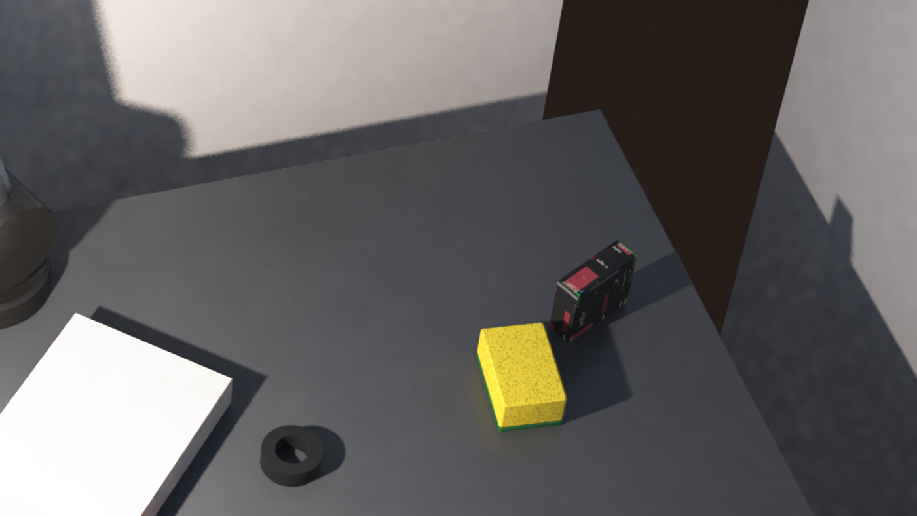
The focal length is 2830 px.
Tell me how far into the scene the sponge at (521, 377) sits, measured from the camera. 264 cm.
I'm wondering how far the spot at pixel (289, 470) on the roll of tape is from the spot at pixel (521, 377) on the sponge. 24 cm.
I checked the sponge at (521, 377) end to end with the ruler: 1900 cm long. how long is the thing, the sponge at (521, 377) It looks closer to 10 cm, so I'd double-check that 1900 cm.
